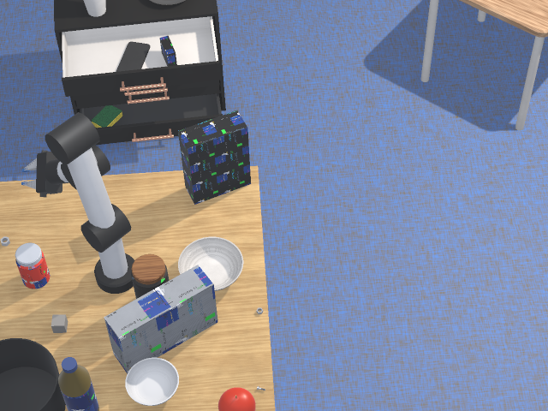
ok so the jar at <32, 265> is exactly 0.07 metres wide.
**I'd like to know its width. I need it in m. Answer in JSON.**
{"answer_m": 0.07}

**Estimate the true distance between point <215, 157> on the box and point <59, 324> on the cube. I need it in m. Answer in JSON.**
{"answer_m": 0.61}

